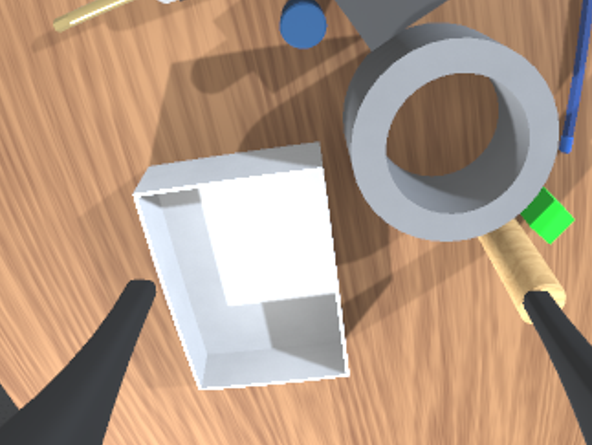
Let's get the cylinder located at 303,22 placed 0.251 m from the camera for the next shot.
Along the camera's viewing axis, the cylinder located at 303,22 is 0.241 m out.
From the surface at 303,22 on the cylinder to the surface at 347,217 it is 0.132 m.
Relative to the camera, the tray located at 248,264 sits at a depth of 0.347 m.
